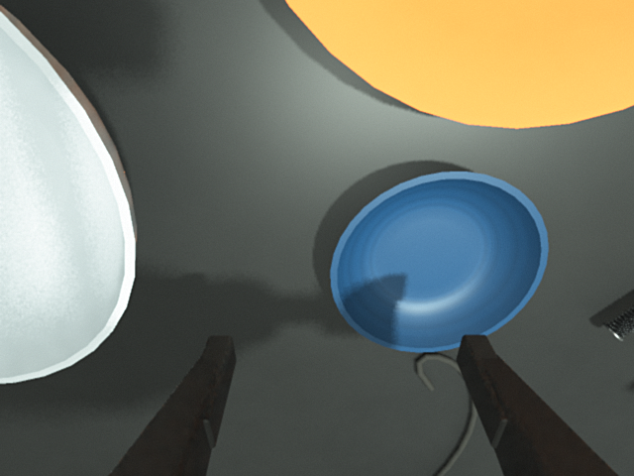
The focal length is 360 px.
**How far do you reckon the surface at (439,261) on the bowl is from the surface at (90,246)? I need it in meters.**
approx. 0.164 m

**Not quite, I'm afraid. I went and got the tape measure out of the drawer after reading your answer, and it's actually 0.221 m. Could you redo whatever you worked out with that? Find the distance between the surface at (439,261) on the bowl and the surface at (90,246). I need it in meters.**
0.221 m

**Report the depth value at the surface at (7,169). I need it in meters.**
approx. 0.209 m

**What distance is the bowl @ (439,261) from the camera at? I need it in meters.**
approx. 0.242 m

